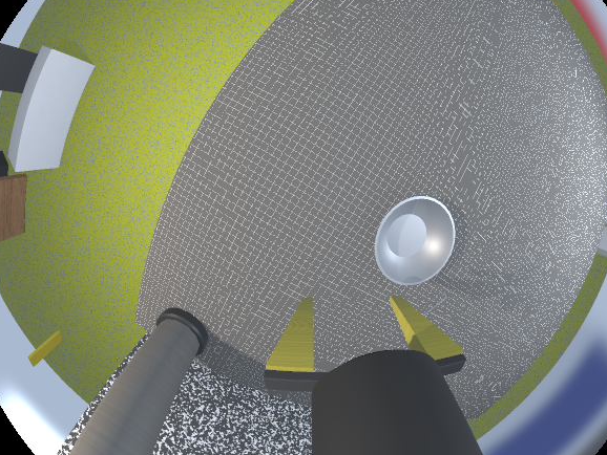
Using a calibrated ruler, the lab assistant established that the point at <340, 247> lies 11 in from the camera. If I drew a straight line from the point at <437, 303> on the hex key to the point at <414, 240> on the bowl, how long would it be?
4.9 in.
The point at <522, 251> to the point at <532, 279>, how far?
4.3 in.
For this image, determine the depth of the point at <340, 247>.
11 in.
